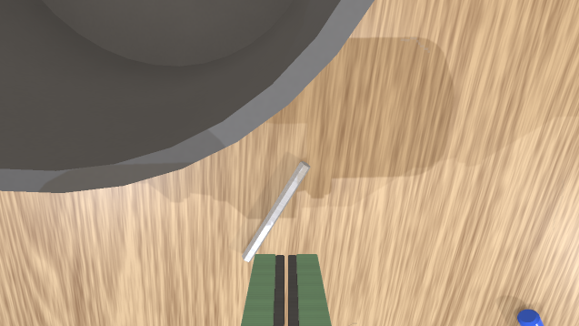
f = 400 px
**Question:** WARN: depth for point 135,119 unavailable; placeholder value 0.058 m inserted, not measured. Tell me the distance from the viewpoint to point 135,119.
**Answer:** 0.067 m

